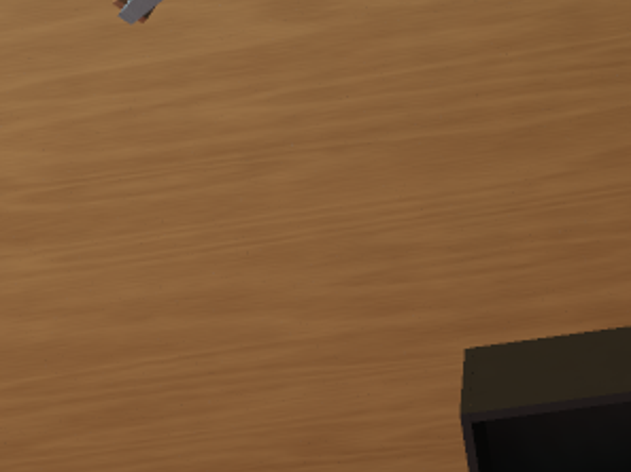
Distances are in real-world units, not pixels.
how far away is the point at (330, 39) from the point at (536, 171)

37 cm

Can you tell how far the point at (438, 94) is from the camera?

425 cm

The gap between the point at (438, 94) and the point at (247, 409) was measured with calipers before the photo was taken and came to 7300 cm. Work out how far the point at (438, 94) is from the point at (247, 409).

I think there's been a mix-up: it looks like 59 cm, not 7300 cm.

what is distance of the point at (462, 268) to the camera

432 cm

